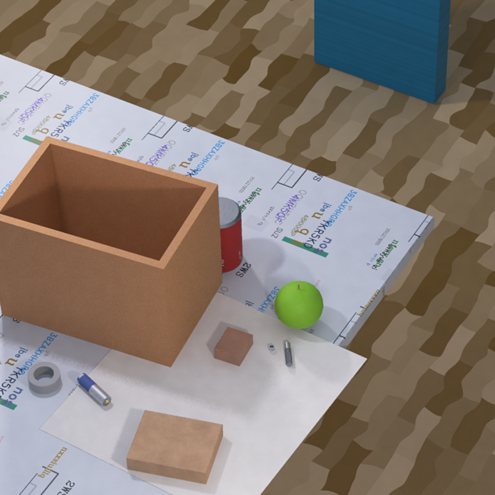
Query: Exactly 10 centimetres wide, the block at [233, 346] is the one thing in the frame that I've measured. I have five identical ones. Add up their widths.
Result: 50 centimetres
